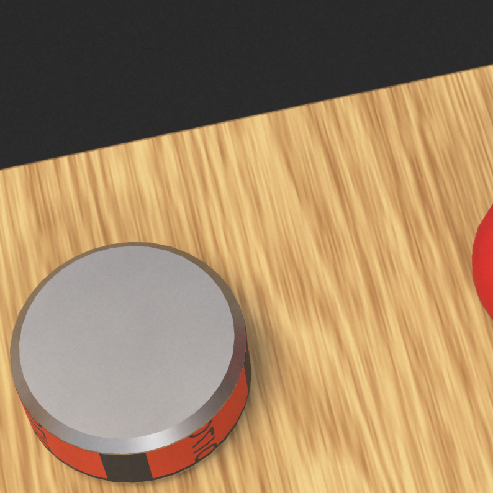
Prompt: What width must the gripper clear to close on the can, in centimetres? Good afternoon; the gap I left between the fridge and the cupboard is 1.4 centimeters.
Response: Roughly 8.4 centimeters.

